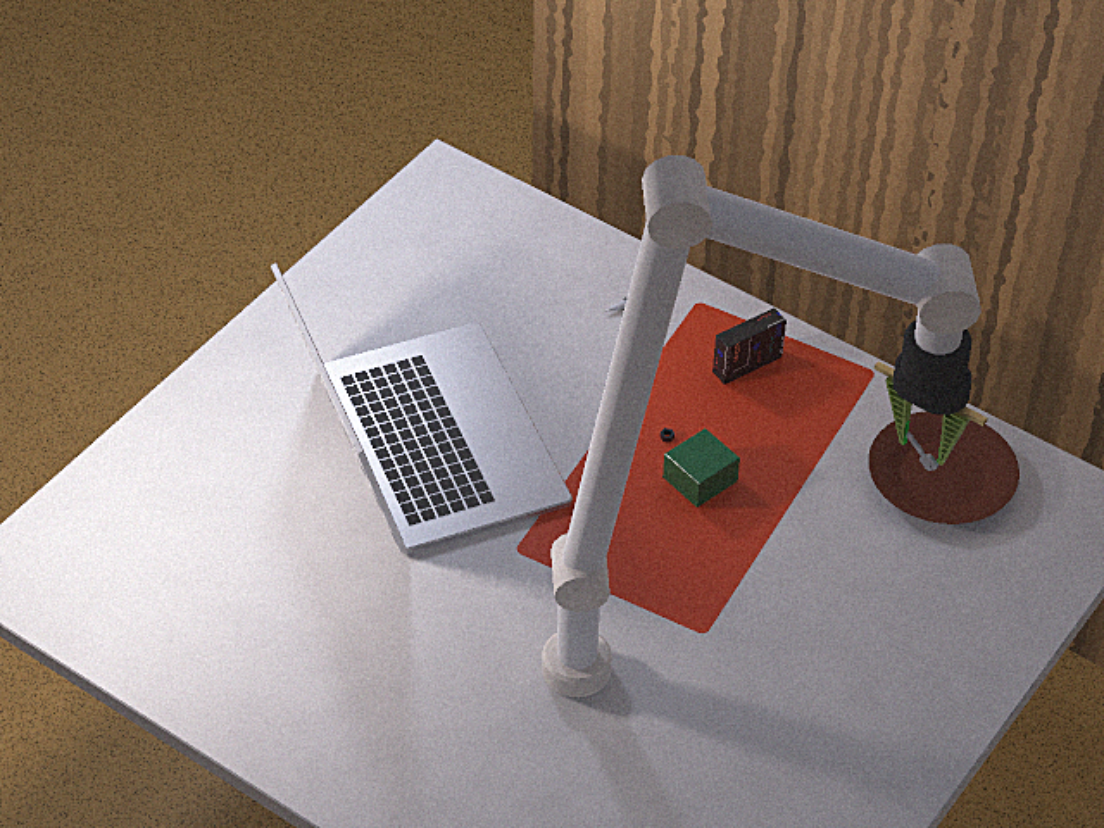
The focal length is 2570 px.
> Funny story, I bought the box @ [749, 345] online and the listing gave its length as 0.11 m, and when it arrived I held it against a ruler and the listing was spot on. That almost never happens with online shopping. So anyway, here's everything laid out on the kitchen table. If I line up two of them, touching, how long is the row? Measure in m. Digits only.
0.22
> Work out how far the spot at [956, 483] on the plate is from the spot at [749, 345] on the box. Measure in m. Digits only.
0.35
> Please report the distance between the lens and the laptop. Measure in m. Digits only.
3.59
